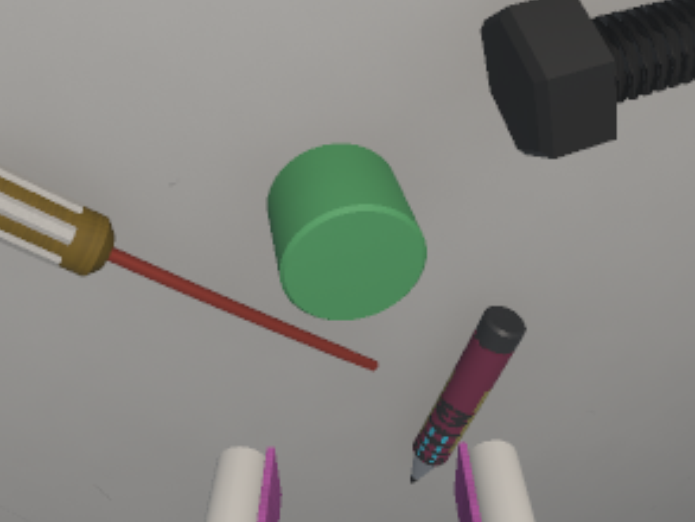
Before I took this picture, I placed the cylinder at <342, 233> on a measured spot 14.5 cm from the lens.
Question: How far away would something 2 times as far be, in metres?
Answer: That would be 0.29 m.

